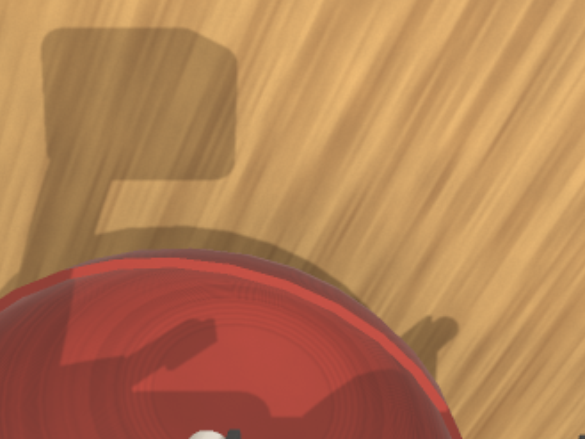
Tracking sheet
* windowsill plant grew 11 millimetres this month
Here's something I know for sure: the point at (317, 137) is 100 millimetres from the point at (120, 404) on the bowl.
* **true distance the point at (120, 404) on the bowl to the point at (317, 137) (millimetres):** 100
